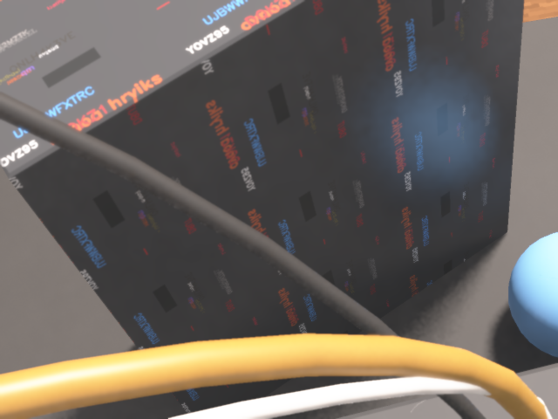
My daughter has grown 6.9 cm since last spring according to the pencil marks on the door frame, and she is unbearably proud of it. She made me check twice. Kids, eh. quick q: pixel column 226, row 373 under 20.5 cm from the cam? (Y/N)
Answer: Y
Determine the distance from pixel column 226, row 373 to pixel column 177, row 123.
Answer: About 9.1 cm.
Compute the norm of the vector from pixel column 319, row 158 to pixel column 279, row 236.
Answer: That's roughly 3.4 cm.
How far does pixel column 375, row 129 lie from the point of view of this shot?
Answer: It's about 29.7 cm away.
